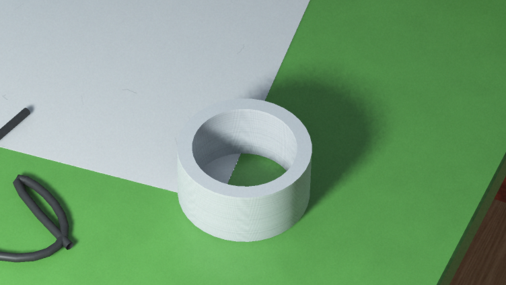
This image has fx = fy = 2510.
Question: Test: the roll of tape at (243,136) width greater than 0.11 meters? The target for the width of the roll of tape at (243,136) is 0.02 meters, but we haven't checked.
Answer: no

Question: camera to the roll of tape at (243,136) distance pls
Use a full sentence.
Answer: Along the camera's viewing axis, the roll of tape at (243,136) is 1.86 meters out.

